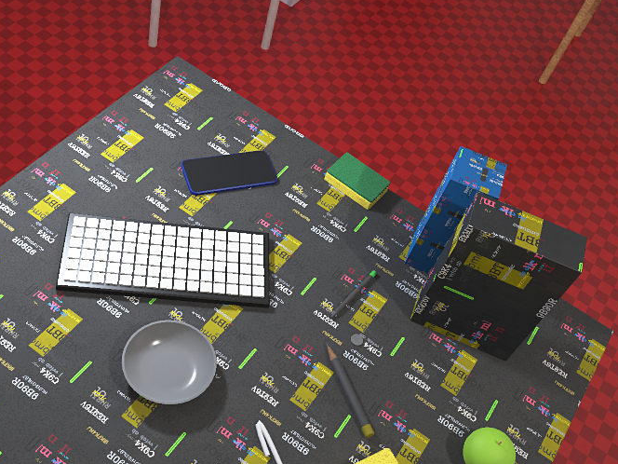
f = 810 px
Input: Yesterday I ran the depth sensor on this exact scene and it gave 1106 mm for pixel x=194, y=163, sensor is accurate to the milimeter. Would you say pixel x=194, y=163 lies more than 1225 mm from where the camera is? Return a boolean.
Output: False
